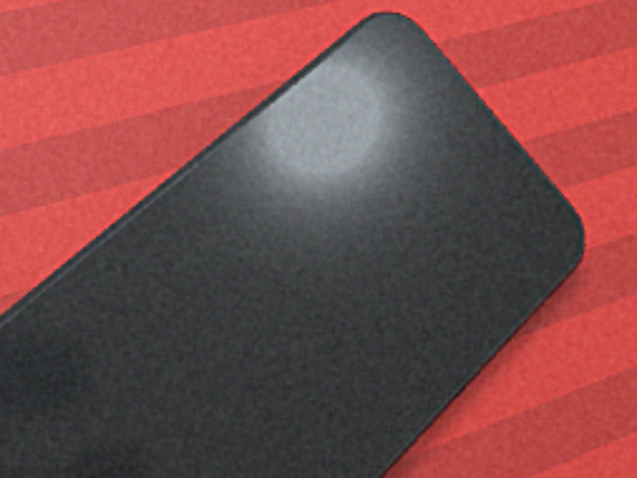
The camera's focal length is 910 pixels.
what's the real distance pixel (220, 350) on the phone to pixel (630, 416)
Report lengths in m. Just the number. 0.103
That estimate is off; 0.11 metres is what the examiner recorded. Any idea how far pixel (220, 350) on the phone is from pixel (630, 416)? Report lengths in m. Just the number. 0.11
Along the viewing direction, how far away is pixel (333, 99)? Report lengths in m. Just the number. 0.217
